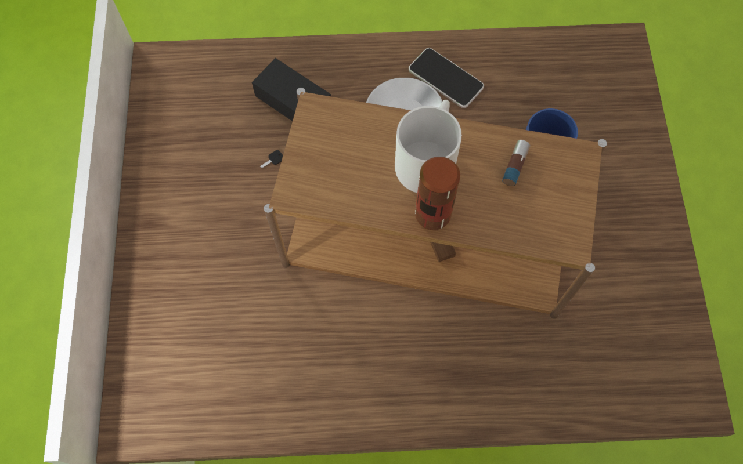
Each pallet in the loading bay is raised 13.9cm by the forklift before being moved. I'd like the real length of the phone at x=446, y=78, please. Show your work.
Depth: about 149.0 cm
Edges: (417, 58), (475, 97)
Span in pixels = sqrt((475 - 417)^2 + (97 - 58)^2) = 70 px
Focal length: about 770 px
Physical span = depth * span in pixels / focal length = 149.0 * 70 / 770 = 13.5 cm
